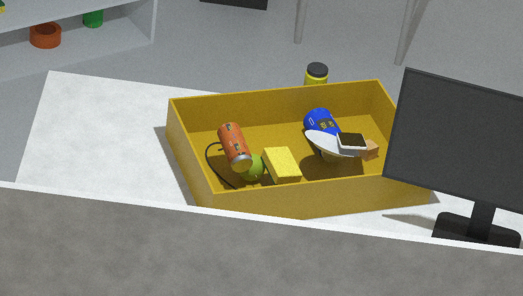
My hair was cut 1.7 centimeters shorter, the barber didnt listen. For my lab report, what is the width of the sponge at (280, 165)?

about 8 centimeters

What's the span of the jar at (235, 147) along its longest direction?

about 14 centimeters

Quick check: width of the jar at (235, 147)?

about 6 centimeters

